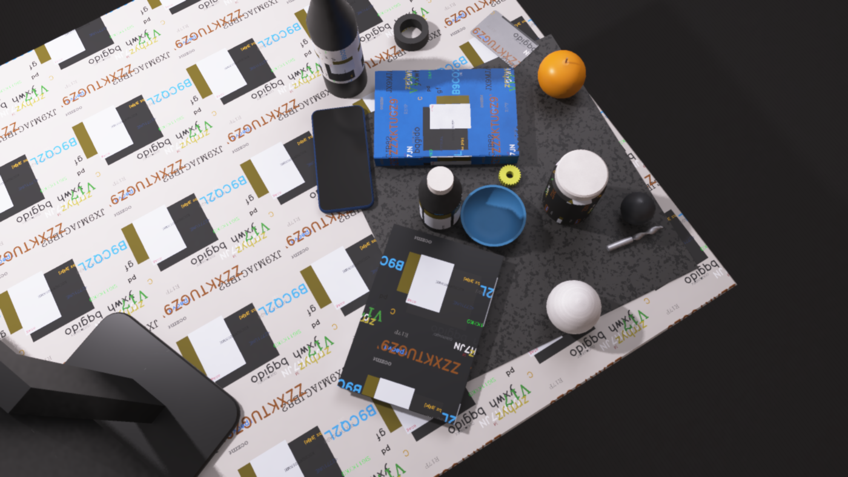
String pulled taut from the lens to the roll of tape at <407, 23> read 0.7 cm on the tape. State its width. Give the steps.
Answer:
0.7 cm can't be right, so I'll go by the picture.
Depth: about 91.9 cm
Endpoints: (394, 32), (428, 32)
Size in the image = 428 - 394 = 34 px
Focal length: about 650 px
Actual size = depth * size in the image / focal length = 91.9 * 34 / 650 = 4.8 cm
